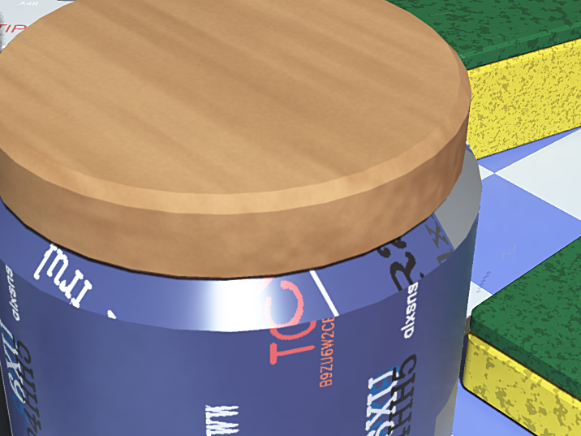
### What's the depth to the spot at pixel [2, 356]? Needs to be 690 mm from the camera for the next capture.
201 mm.

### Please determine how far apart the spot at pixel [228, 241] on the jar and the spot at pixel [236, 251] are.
2 mm.

